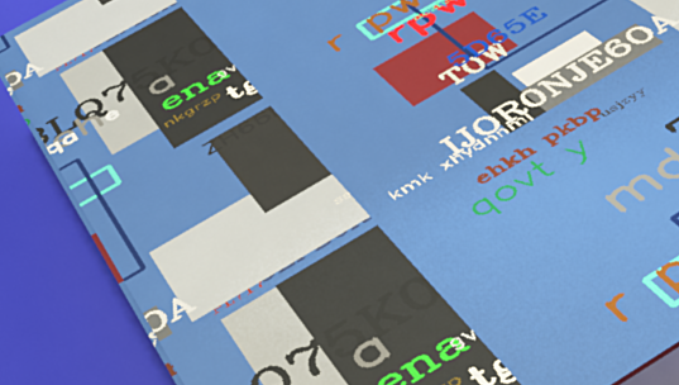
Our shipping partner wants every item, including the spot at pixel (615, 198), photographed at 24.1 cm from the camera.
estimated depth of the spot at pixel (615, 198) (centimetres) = 20.6
